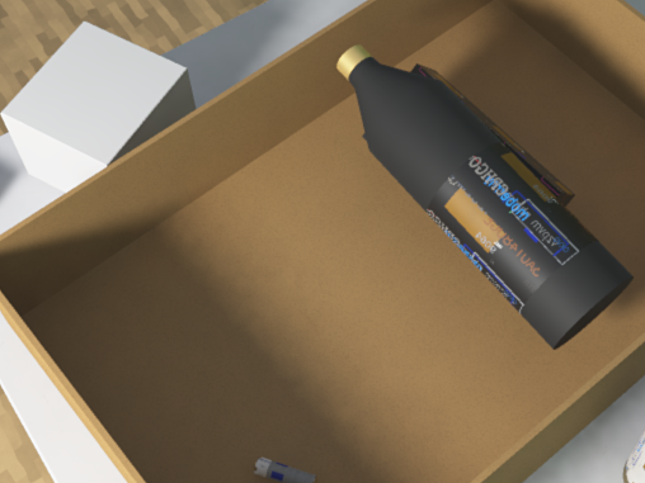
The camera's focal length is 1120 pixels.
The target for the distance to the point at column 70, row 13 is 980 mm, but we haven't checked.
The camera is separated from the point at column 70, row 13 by 2017 mm.
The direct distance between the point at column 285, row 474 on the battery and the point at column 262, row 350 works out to 120 mm.
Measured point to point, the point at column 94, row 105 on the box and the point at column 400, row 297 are 322 mm apart.
